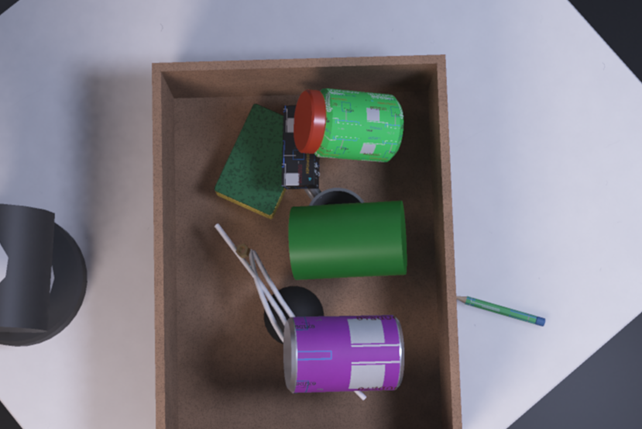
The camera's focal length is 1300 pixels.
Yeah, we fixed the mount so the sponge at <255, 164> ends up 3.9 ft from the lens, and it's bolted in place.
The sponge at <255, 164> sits 3.9 ft from the camera.
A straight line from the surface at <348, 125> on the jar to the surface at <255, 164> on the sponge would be 0.4 ft long.
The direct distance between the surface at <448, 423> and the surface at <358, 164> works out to 0.8 ft.
